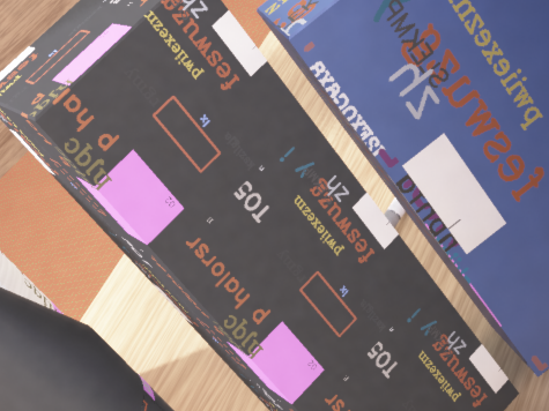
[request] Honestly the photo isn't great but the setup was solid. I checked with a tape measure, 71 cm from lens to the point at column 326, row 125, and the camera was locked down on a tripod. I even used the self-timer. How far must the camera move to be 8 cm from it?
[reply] 63 cm.
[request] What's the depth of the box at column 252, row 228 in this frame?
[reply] 37.9 cm.
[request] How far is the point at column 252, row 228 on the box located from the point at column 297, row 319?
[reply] 3.7 cm.
